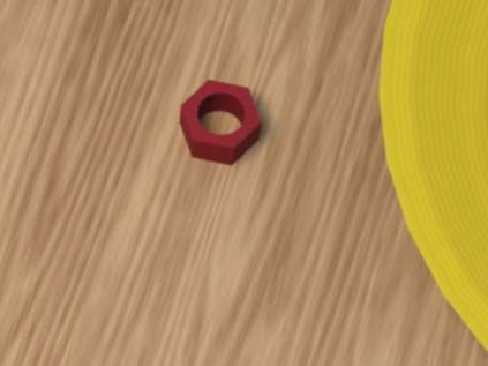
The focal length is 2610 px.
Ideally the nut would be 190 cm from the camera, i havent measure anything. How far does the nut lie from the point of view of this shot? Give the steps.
Real span ≈ 2.2 cm
Edge pixels: (180, 114), (260, 130)
Span in the image = √((260 - 180)² + (130 - 114)²) = 82 px
Depth = focal length × real span / span in the image = 2610 × 2.2 / 82 = 70.0 cm
